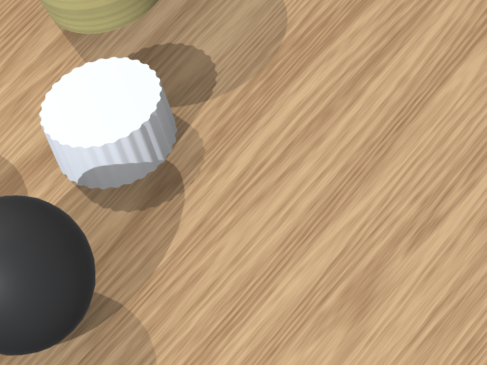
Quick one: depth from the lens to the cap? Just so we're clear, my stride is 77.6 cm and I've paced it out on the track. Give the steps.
Actual size ≈ 4.8 cm
Opposite edges: (51, 148), (166, 97)
Apparent size = √((166 − 51)² + (148 − 97)²) = 126 px
Focal length ≈ 1890 px
Depth = focal length × actual size / apparent size = 1890 × 4.8 / 126 = 72.0 cm
